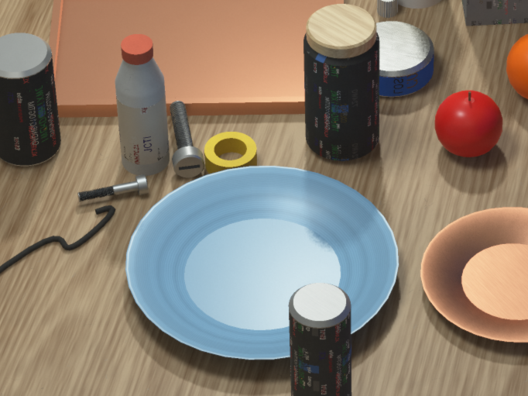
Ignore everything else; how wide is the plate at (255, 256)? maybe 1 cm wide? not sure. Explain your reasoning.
Depth ≈ 242.0 cm
Opposite edges: (126, 262), (398, 262)
Size in pixels = 398 − 126 = 272 px
Focal length ≈ 2620 px
Actual size = depth × size in pixels ÷ focal length = 242.0 × 272 ÷ 2620 = 25.1 cm
